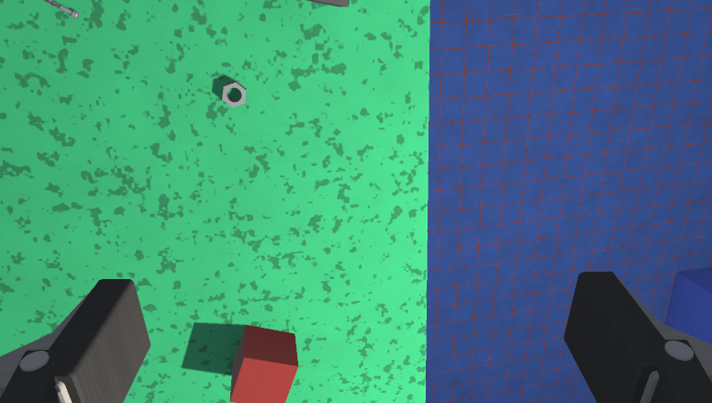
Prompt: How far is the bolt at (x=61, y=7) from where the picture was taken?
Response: 0.332 meters.

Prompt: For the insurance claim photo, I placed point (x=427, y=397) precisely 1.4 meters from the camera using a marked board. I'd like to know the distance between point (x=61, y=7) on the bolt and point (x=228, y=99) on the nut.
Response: 0.123 meters.

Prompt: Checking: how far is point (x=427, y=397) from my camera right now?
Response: 1.4 meters.

